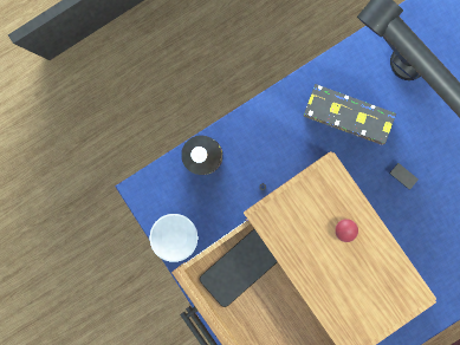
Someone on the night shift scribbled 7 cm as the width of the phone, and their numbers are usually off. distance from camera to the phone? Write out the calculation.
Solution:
True size ≈ 7.5 cm
Opposite edges: (226, 254), (252, 284)
Size in the image = √((252 - 226)² + (284 - 254)²) = 40 px
Focal length ≈ 2730 px
Depth = focal length · true size / size in the image = 2730 · 7.5 / 40 = 511.9 cm
